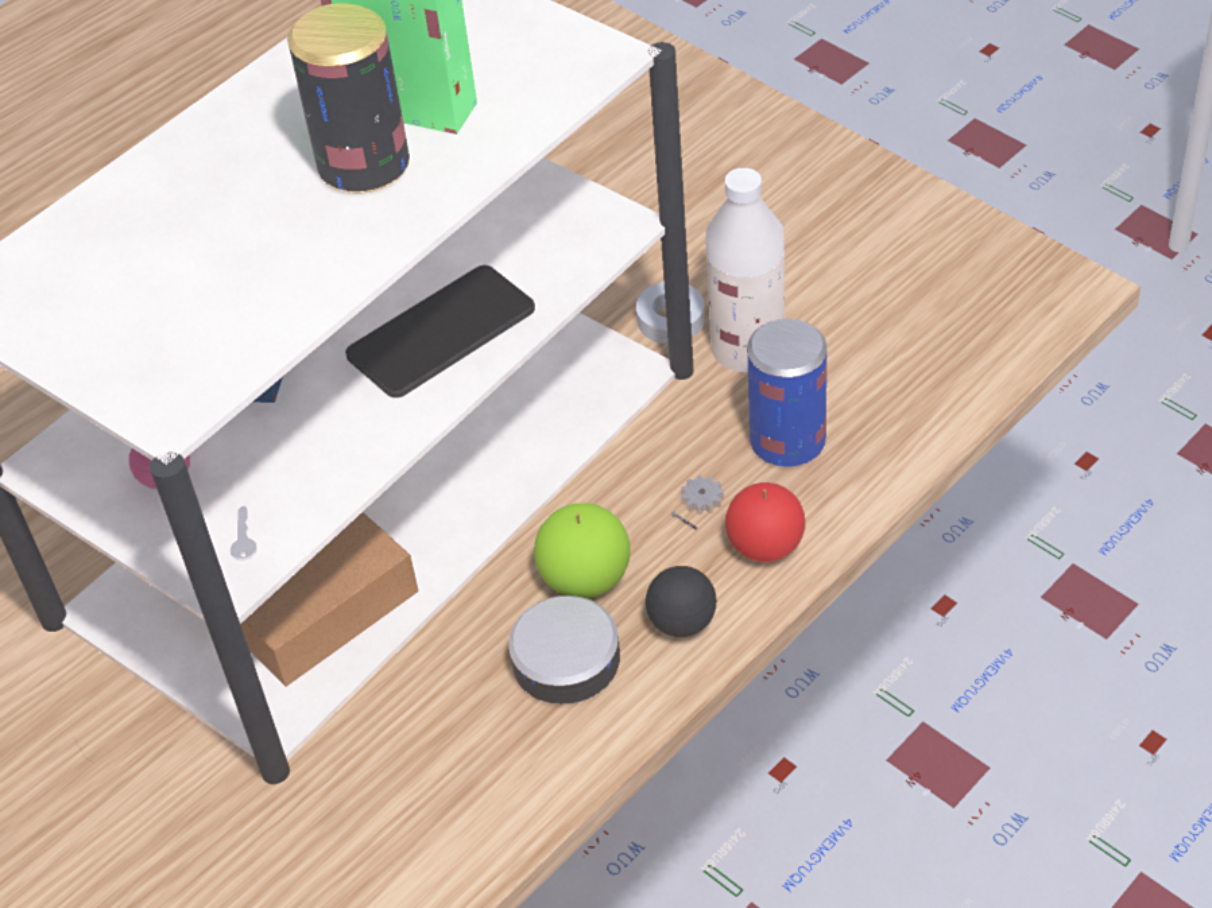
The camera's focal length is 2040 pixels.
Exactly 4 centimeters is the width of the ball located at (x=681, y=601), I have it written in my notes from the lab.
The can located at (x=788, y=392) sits 122 centimeters from the camera.
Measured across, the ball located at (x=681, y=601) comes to 4 centimeters.
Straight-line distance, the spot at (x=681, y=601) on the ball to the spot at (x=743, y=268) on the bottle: 22 centimeters.
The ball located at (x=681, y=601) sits 116 centimeters from the camera.
